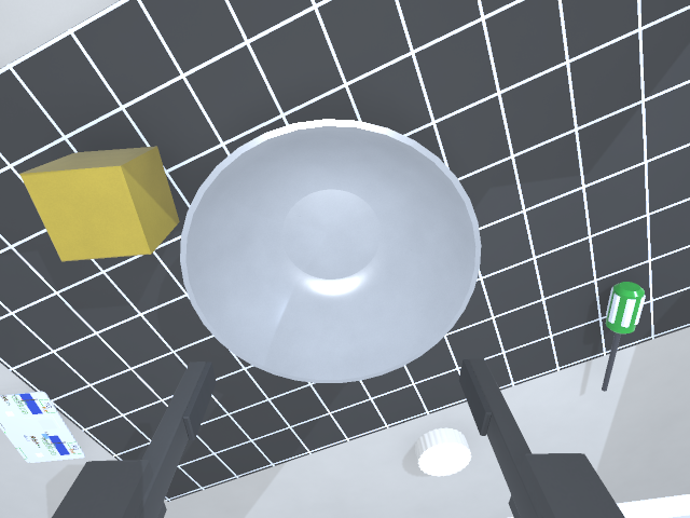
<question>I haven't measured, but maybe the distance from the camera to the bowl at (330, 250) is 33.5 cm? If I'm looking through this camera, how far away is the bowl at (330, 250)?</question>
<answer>25.8 cm</answer>
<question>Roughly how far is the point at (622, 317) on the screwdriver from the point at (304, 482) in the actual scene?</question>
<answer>33.2 cm</answer>
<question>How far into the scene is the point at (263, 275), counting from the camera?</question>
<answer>25.5 cm</answer>
